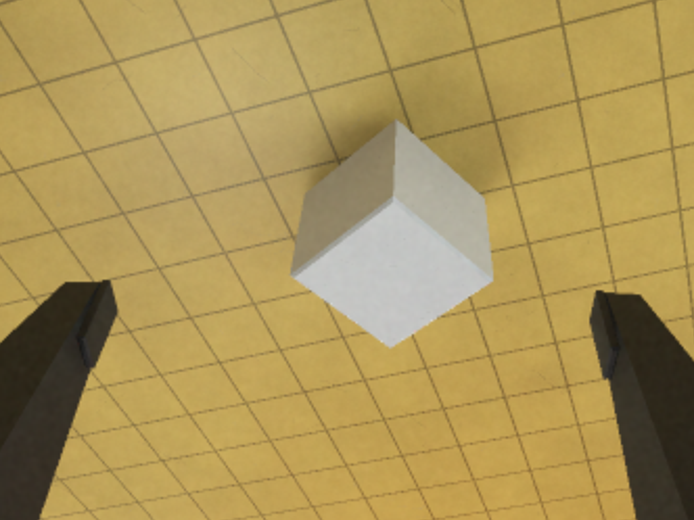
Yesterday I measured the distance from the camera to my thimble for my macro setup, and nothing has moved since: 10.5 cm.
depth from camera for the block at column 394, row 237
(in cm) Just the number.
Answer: 23.9
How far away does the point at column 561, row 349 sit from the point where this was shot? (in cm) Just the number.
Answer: 32.9
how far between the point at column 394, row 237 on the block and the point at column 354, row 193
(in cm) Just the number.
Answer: 2.3
